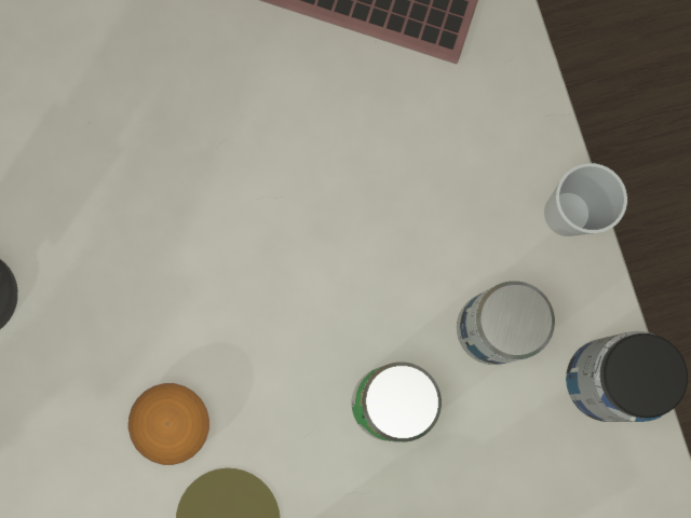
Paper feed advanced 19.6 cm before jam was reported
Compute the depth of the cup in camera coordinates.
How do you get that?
Real span ≈ 7.4 cm
Edges: (547, 203), (625, 194)
Apparent span = √((625 - 547)² + (203 - 194)²) = 79 px
Focal length ≈ 1230 px
Depth = focal length · real span / apparent span = 1230 · 7.4 / 79 = 115.2 cm
